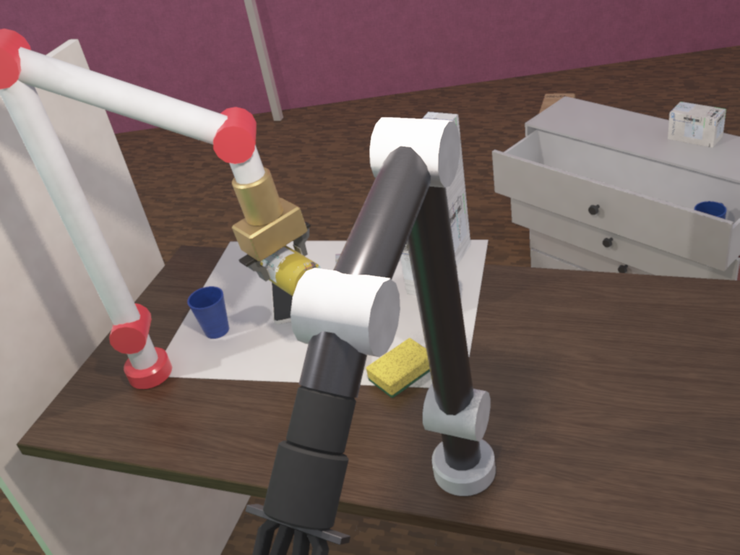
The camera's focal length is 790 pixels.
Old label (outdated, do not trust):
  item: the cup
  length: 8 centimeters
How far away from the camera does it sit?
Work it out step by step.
True size ≈ 9.7 cm
Edge pixels: (200, 289), (225, 334)
Apparent size = sqrt((225 - 200)^2 + (334 - 289)^2) = 51 px
Distance from the camera = focal length * true size / apparent size = 790 * 9.7 / 51 = 150.3 cm
